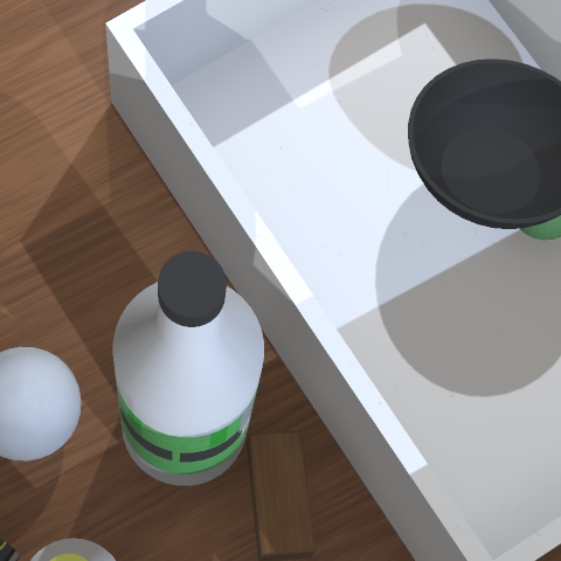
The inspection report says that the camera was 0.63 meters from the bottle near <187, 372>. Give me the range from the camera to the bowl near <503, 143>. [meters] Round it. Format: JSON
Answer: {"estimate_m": 0.82}
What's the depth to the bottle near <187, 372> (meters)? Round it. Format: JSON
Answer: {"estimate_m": 0.63}
